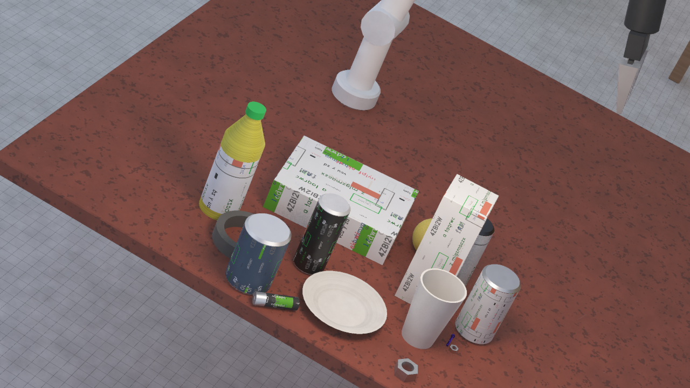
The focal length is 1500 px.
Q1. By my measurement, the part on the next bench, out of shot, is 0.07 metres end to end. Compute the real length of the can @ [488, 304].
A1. I'd put the can @ [488, 304] at 0.13 metres.

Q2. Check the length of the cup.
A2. It's about 0.13 metres long.

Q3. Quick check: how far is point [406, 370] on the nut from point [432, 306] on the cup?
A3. That's roughly 0.1 metres.

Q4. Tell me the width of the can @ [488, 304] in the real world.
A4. It measures about 0.06 metres.

